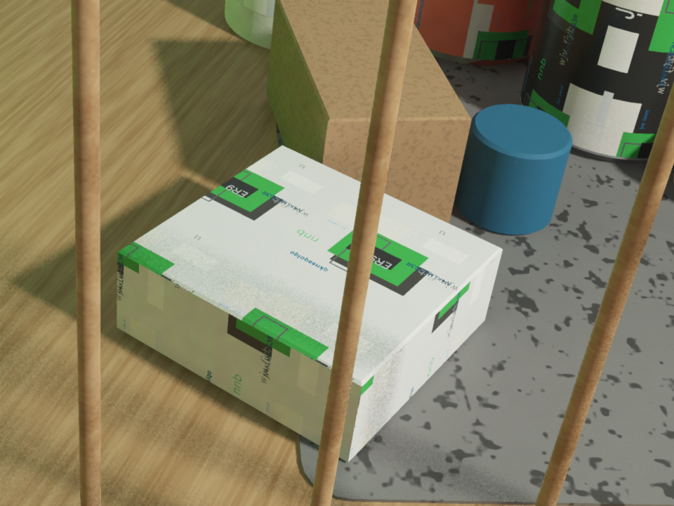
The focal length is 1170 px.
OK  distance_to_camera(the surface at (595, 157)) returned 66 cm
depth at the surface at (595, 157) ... 66 cm
